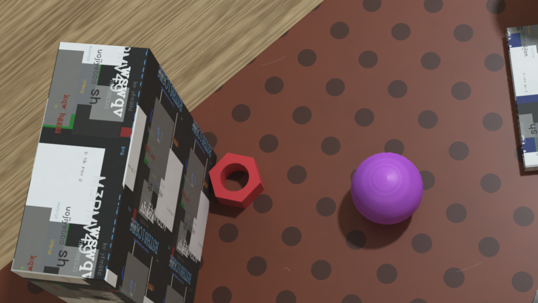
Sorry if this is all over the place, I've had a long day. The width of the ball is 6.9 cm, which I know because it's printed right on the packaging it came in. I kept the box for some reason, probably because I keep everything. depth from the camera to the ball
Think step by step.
Physical size = 6.9 cm (your figure)
Edges: (351, 188), (422, 188)
Size in pixels = 422 − 351 = 71 px
Focal length ≈ 1070 px
Distance from the camera = focal length × physical size ÷ size in pixels = 1070 × 6.9 ÷ 71 = 104.0 cm
